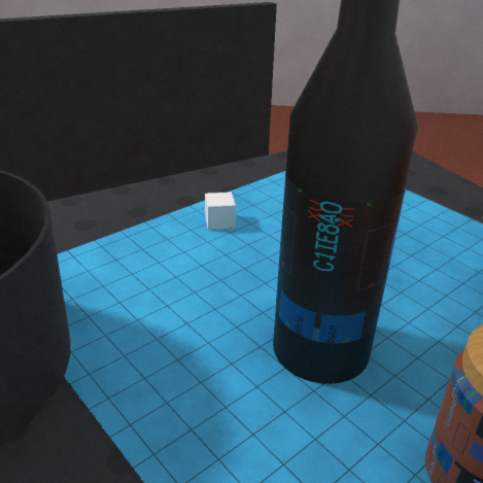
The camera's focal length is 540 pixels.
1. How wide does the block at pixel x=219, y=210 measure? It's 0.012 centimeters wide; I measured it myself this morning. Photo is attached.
It looks closer to 3 centimeters, so I'd double-check that 0.012 centimeters.
